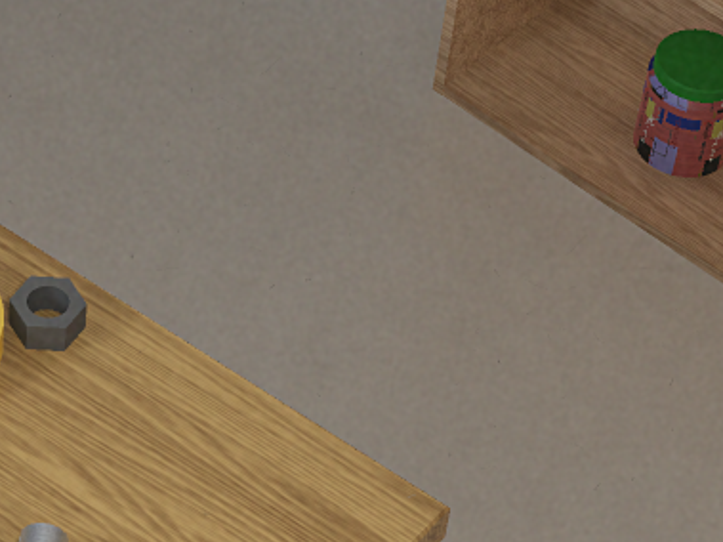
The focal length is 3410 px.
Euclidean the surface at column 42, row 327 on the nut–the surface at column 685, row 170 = 3.9 ft
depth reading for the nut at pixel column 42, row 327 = 6.3 ft
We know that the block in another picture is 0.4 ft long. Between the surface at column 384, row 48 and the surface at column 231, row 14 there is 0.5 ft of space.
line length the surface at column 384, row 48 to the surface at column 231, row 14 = 0.5 ft
